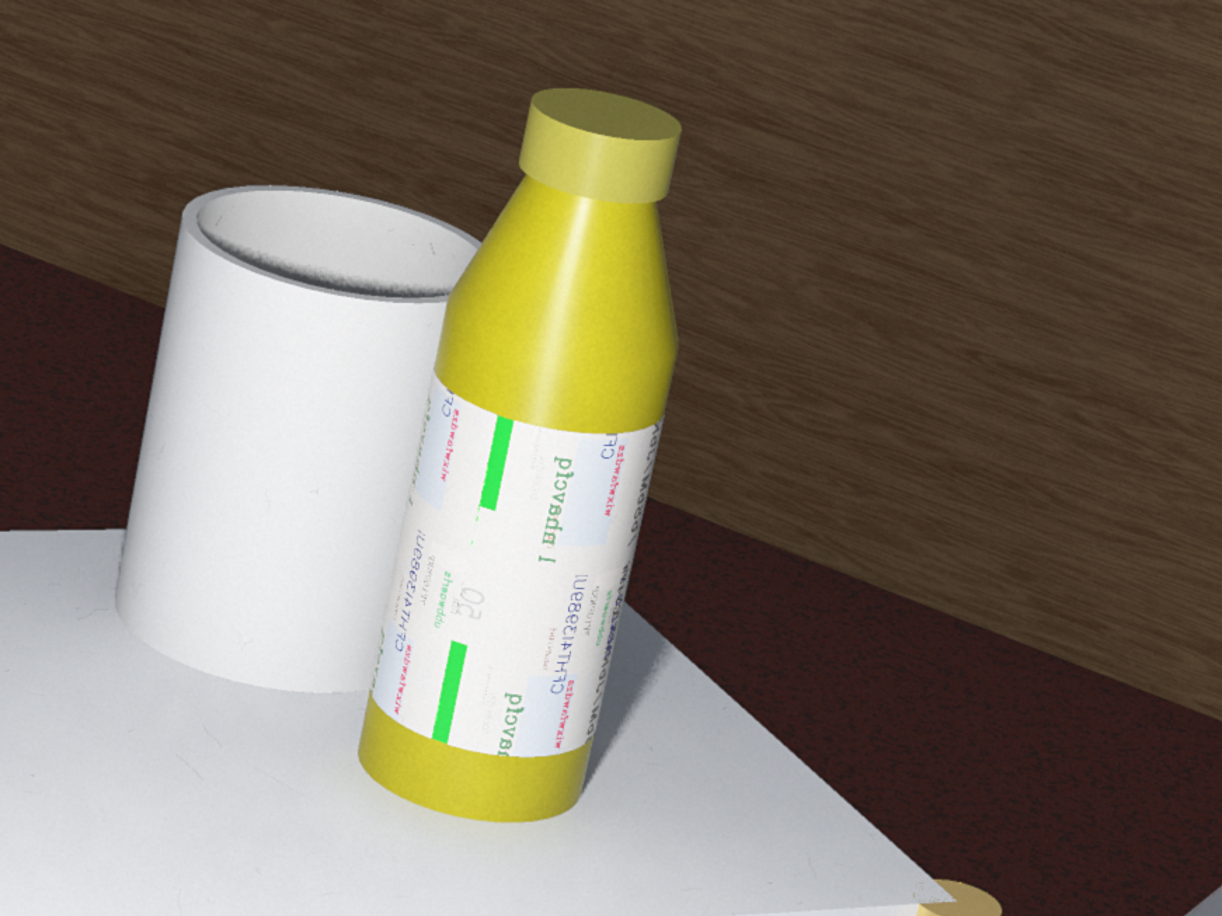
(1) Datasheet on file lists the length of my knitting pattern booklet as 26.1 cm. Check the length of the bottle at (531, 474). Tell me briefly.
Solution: Approximately 14.9 cm.
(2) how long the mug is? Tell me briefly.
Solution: Approximately 11 cm.
